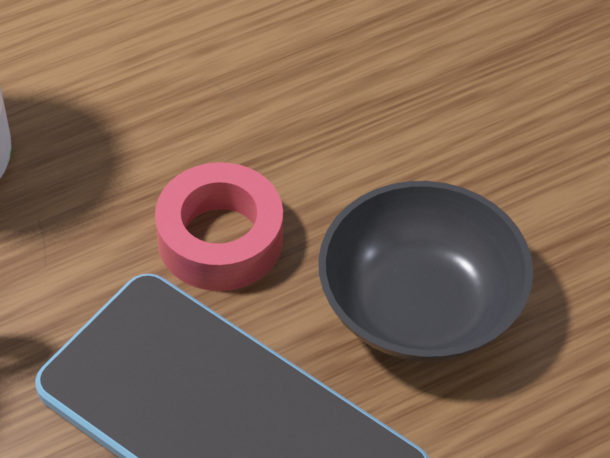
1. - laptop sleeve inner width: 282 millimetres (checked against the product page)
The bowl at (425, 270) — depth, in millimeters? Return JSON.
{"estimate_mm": 736}
